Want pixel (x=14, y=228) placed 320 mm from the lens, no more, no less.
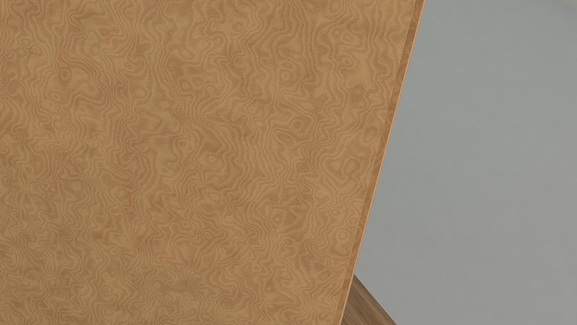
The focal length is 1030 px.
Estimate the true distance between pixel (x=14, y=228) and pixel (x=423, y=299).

roughly 1745 mm

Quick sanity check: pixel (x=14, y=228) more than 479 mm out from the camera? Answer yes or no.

yes

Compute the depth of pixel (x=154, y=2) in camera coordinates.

roughly 479 mm

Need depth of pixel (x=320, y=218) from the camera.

roughly 536 mm

